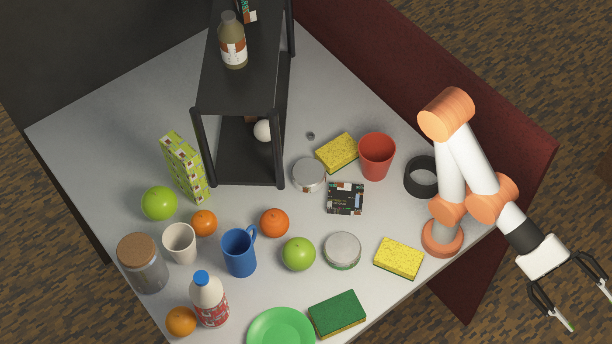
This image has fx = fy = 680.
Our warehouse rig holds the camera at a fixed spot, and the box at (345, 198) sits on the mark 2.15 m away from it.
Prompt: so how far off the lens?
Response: 2.15 m

